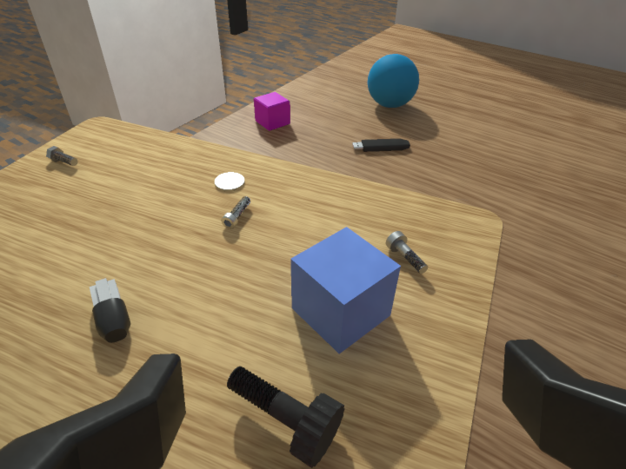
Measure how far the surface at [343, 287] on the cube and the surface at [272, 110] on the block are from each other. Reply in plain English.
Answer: Just about 20.2 cm.
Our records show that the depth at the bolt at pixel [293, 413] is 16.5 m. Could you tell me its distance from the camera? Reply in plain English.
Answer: I think there's been a mix-up: it looks like 16.5 cm, not 16.5 m.
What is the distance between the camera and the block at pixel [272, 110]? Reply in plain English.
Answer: The depth is 34.7 cm.
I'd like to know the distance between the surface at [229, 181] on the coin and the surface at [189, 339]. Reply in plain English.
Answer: My estimate is 12.3 cm.
